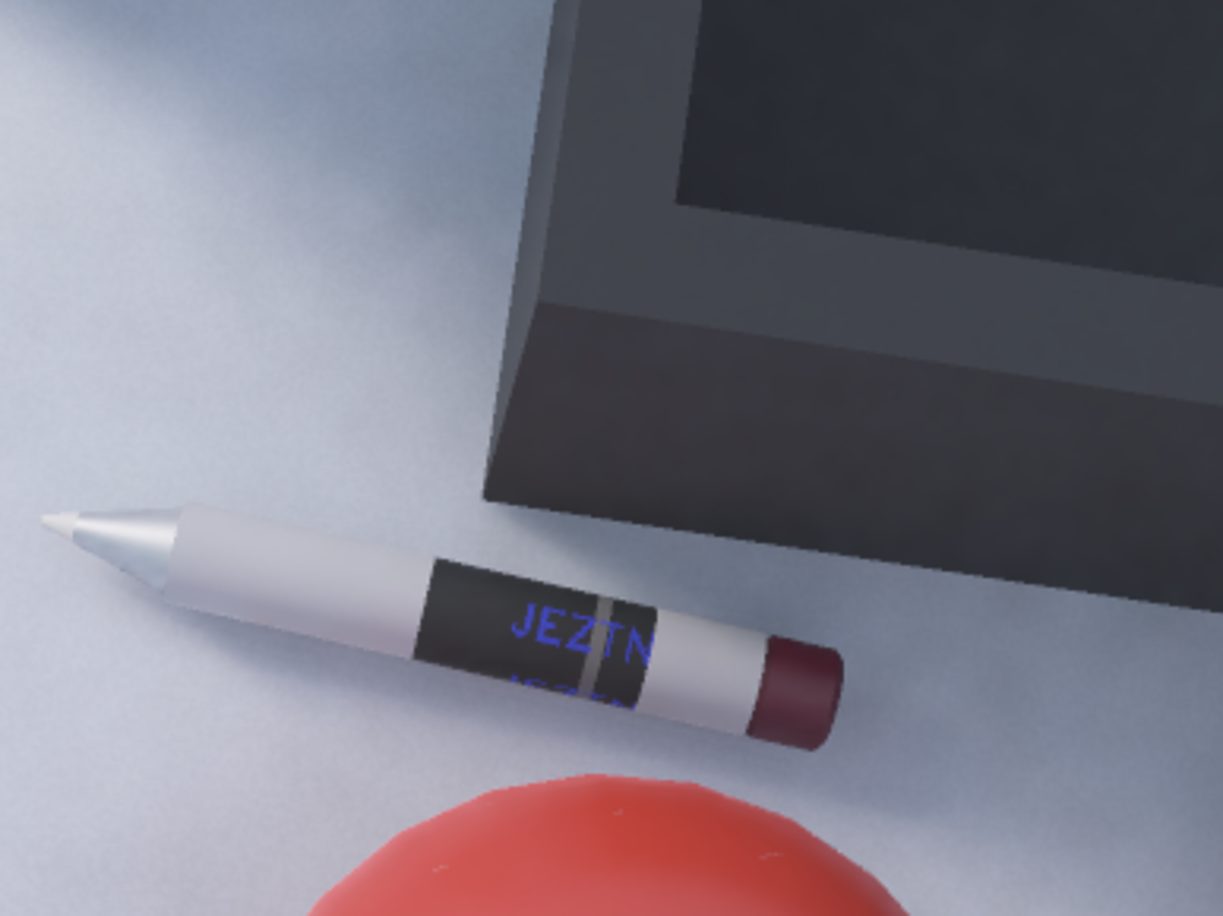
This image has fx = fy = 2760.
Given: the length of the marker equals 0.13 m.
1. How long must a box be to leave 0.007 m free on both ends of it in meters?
0.144 m
